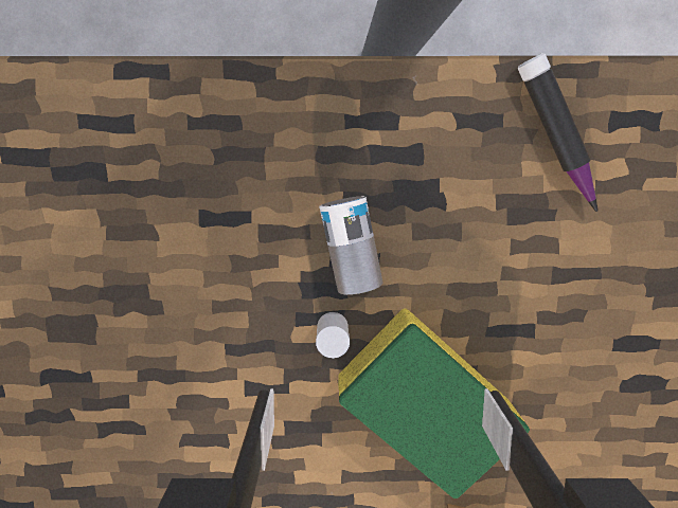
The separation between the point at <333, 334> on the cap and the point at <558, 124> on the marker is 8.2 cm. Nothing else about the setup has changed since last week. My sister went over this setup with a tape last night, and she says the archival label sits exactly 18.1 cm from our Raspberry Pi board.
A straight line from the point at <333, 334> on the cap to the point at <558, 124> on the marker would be 8.2 cm long.
